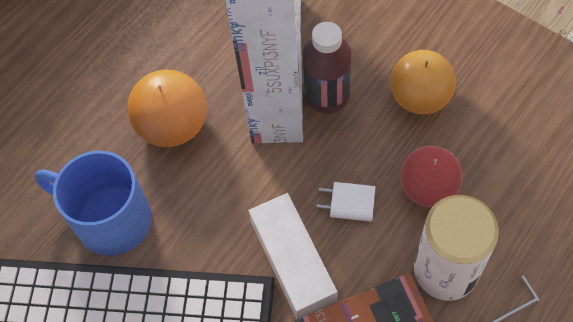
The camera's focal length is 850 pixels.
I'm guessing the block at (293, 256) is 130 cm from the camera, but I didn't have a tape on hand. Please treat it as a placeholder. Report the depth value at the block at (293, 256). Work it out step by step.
Physical size ≈ 11.9 cm
Endpoints: (267, 201), (318, 309)
Apparent size = √((318 − 267)² + (309 − 201)²) = 119 px
Distance from the camera = focal length × physical size ÷ apparent size = 850 × 11.9 ÷ 119 = 85.0 cm
